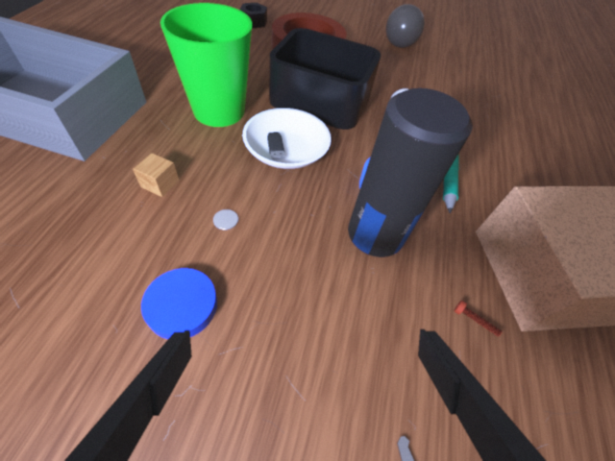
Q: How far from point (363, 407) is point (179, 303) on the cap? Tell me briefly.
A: Just about 14.8 cm.
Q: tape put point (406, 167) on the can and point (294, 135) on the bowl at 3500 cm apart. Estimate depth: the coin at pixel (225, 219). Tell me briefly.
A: It's about 30.4 cm away.
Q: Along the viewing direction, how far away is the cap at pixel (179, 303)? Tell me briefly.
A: I'd say 24.4 cm.
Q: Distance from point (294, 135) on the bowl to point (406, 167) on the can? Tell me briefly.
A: I think there's been a mix-up: it looks like 19.6 cm, not 3500 cm.
